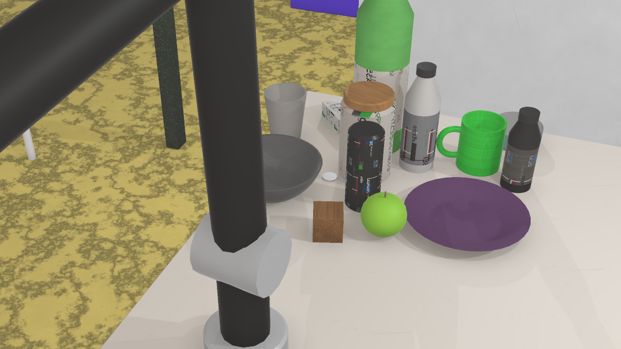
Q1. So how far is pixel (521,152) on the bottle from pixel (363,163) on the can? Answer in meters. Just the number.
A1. 0.249

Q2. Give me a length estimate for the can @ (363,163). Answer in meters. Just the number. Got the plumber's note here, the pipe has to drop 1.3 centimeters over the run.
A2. 0.126

